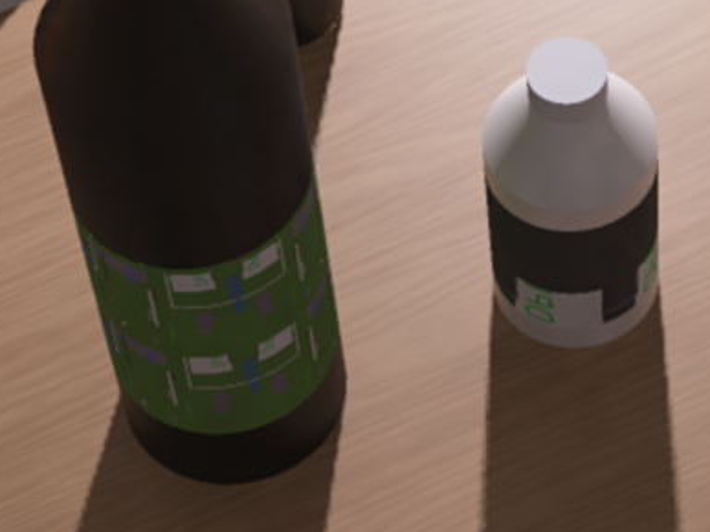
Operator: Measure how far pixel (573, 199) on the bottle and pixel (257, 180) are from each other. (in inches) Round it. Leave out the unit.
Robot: 6
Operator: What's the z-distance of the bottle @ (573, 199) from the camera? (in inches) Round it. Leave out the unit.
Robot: 51
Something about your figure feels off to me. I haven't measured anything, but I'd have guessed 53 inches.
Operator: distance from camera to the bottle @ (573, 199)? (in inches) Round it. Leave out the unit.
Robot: 51
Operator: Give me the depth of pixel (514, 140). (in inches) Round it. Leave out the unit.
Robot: 51
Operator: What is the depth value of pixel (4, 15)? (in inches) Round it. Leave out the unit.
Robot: 59
